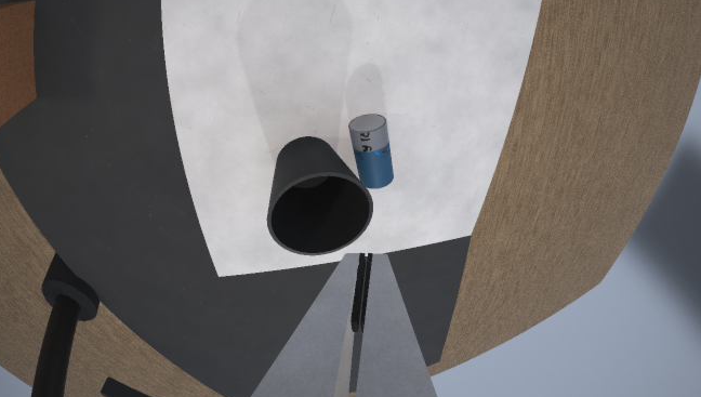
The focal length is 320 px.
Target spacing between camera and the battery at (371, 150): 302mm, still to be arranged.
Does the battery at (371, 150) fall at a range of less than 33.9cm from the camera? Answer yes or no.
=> yes
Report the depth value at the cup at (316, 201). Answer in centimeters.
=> about 29.3cm
